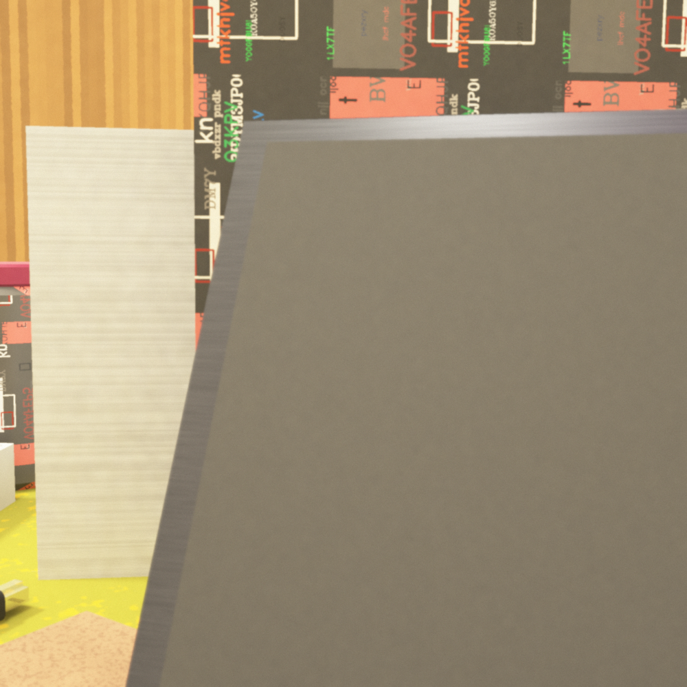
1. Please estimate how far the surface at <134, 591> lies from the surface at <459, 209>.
0.277 m
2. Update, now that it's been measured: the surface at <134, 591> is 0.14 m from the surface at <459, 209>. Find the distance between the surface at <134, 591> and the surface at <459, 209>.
0.14 m
